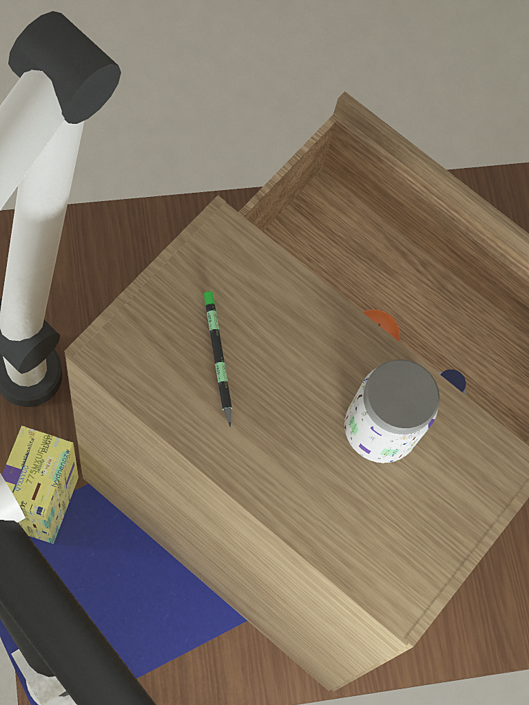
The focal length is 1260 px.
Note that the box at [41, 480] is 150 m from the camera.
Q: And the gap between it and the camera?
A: I think there's been a mix-up: it looks like 150.3 cm, not 150 m.
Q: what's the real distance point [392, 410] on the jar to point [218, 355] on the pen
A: 19.9 cm
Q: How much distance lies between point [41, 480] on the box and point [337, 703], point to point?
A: 117.9 cm
